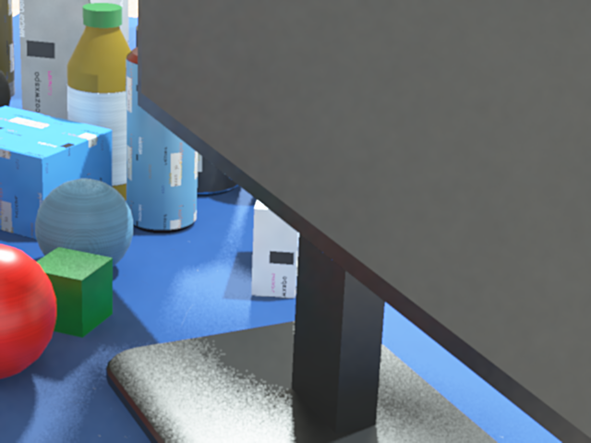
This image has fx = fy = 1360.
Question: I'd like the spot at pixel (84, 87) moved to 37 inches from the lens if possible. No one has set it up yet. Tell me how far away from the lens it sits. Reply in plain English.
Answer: Close to 41 inches.

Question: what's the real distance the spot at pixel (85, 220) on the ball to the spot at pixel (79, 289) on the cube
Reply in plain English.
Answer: About 3 inches.

